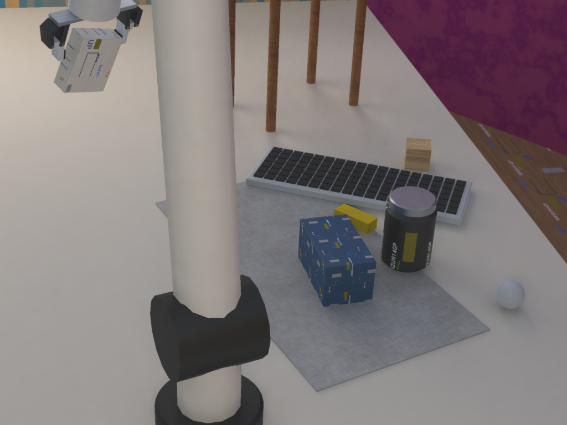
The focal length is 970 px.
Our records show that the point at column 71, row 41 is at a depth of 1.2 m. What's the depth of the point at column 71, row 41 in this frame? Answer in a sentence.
The point at column 71, row 41 sits 1.2 m from the camera.
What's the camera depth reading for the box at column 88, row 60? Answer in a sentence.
The depth at the box at column 88, row 60 is 1.213 m.
